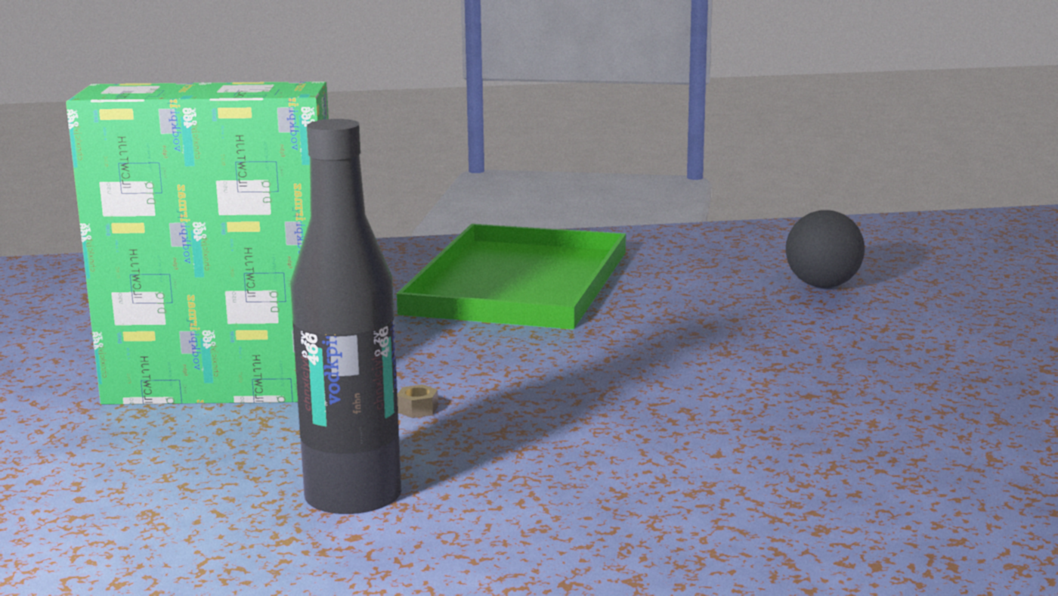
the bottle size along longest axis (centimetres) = 23.6
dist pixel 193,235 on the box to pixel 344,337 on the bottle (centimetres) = 21
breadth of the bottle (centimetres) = 5.9
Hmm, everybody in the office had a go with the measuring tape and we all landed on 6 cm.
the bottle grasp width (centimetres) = 6
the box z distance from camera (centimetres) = 103.8
